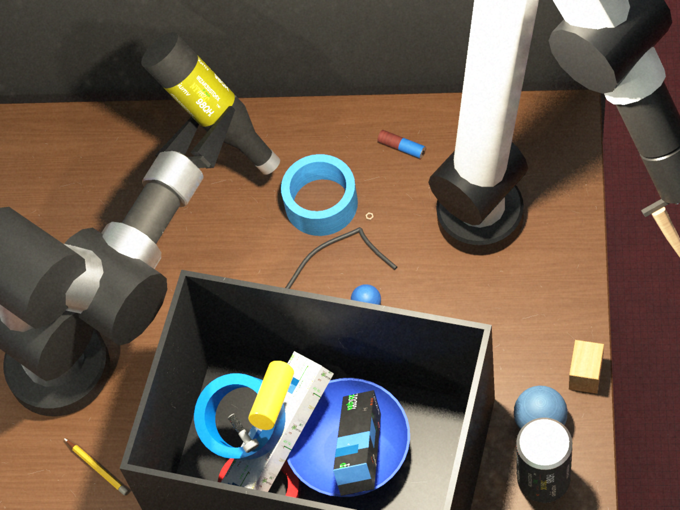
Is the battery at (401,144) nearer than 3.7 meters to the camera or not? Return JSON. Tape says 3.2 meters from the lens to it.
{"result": true}
